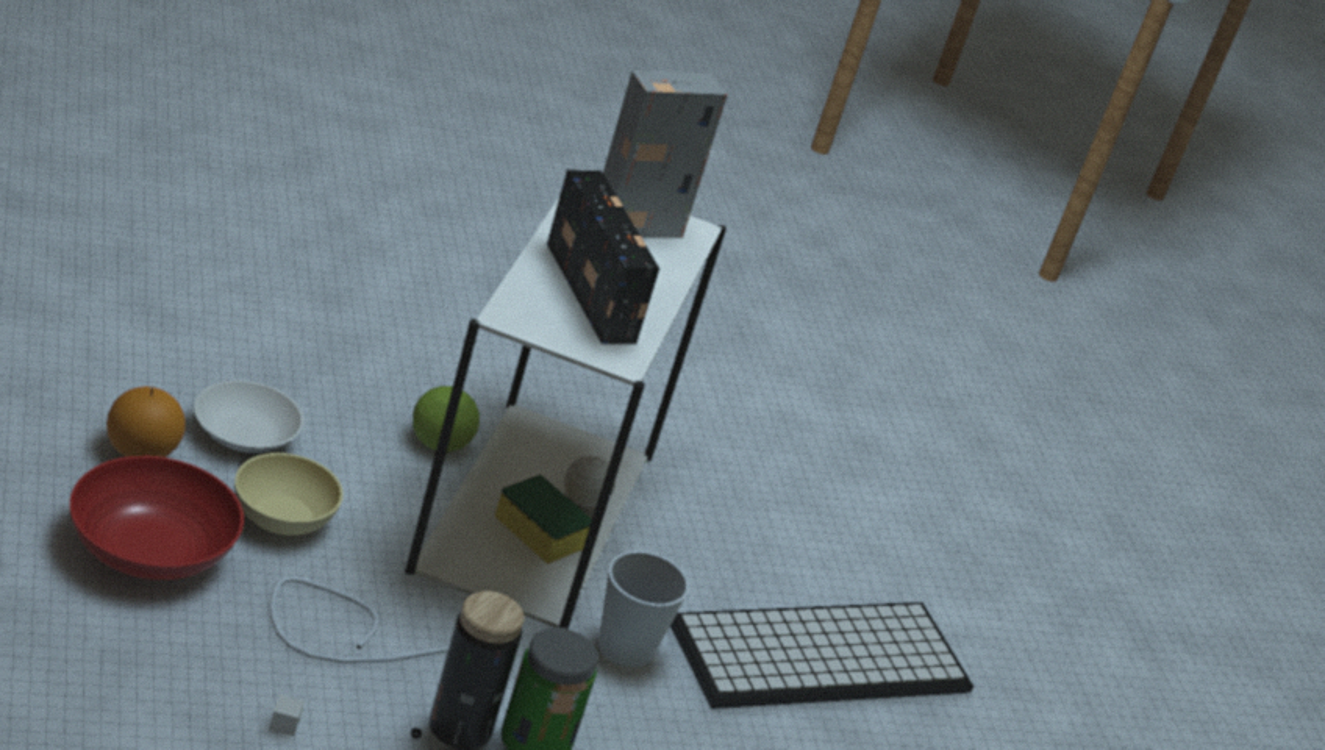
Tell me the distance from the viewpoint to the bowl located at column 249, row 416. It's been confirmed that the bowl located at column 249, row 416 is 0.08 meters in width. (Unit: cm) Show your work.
Real size ≈ 8.0 cm (your figure)
Opposite edges: (194, 408), (302, 424)
Apparent size = √((302 - 194)² + (424 - 408)²) = 109 px
Focal length ≈ 2370 px
Distance = focal length · real size / apparent size = 2370 · 8.0 / 109 = 173.9 cm
